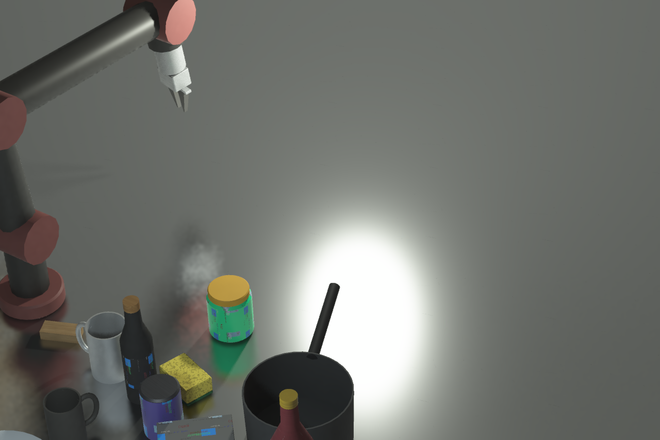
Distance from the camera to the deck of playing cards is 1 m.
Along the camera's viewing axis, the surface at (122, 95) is 3.97 m out.
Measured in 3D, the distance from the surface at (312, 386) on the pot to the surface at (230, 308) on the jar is 0.23 m.
